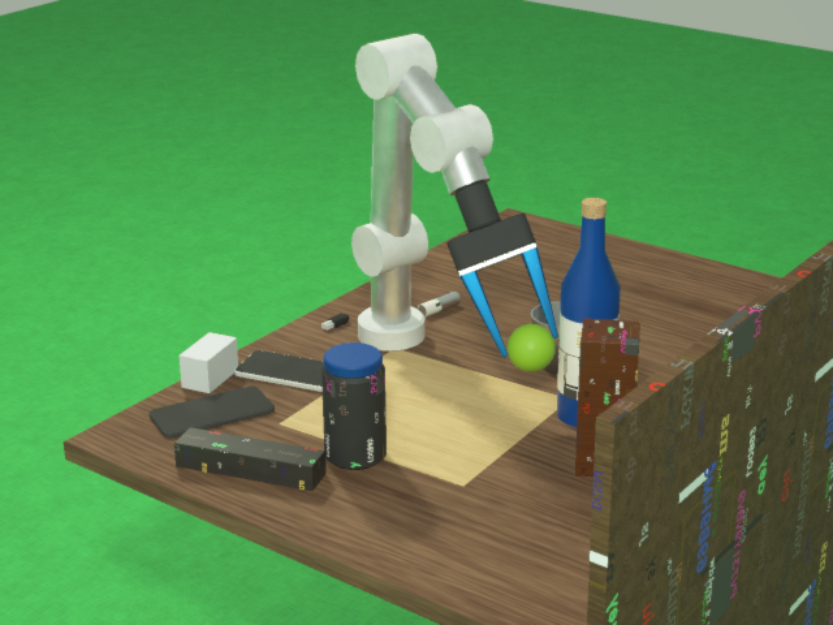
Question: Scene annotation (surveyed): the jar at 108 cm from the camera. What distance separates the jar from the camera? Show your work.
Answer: Depth = 108.0 cm (your figure)
So the depth is 108.0 cm.
